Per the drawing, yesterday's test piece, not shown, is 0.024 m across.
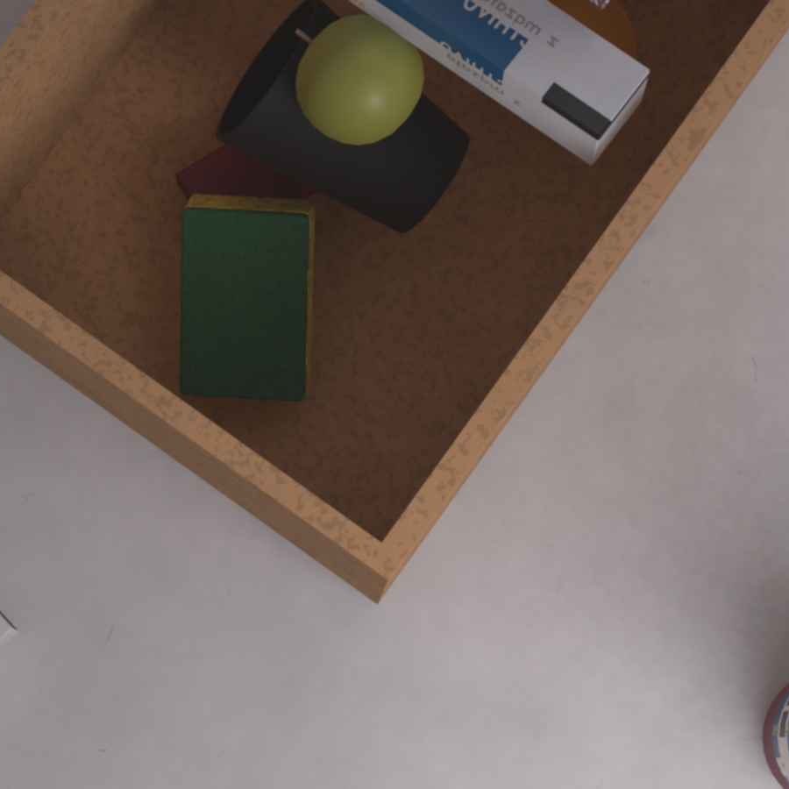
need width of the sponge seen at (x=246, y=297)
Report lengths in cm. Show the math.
Depth ≈ 176.5 cm
Edge pixels: (180, 296), (312, 299)
Size in pixels = √((312 − 180)² + (299 − 296)²) = 132 px
Focal length ≈ 3360 px
Real size = depth × size in pixels / focal length = 176.5 × 132 / 3360 = 6.9 cm
